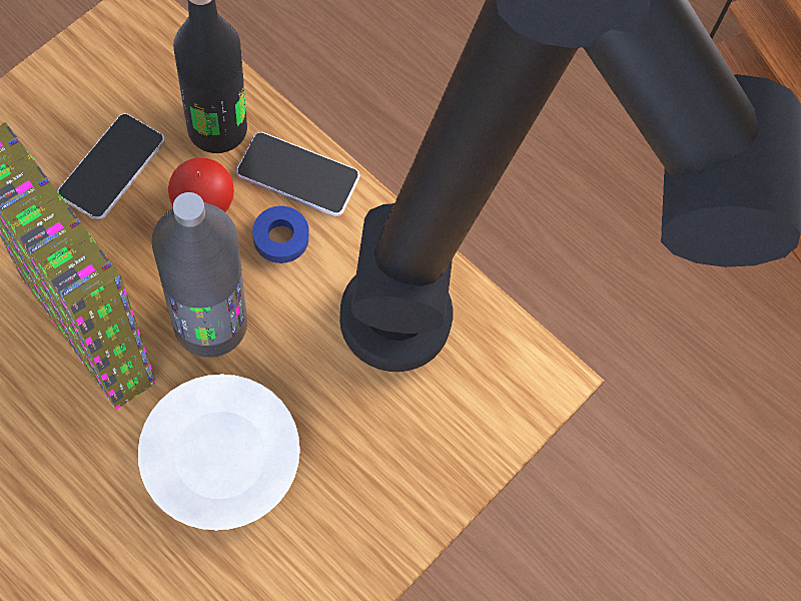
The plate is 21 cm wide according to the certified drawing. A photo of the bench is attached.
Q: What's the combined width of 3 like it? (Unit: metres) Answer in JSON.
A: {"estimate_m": 0.63}
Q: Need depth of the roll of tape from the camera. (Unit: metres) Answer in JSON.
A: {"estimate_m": 1.84}
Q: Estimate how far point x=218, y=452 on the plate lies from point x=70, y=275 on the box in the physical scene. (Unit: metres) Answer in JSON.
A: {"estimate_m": 0.4}
